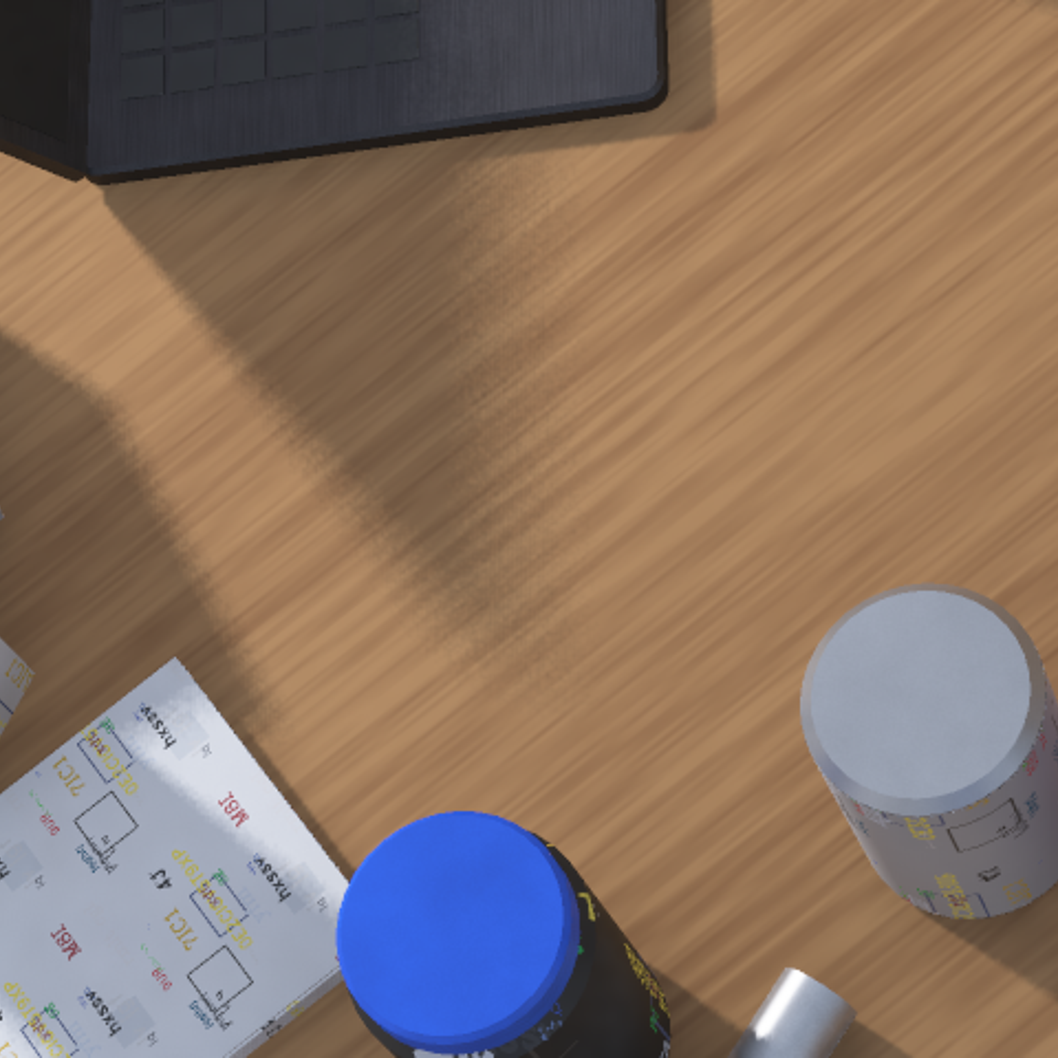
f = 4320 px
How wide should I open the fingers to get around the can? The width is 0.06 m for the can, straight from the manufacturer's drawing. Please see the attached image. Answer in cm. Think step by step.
True span = 6.0 cm (given)
There's nothing to calculate: the width is 6.0 cm.
